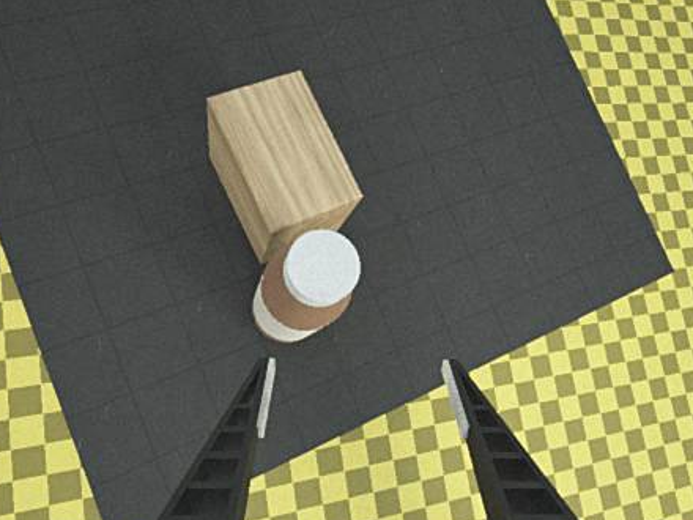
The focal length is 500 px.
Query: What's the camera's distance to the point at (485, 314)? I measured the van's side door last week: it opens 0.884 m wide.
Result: 0.352 m.
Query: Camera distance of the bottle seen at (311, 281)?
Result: 0.199 m.
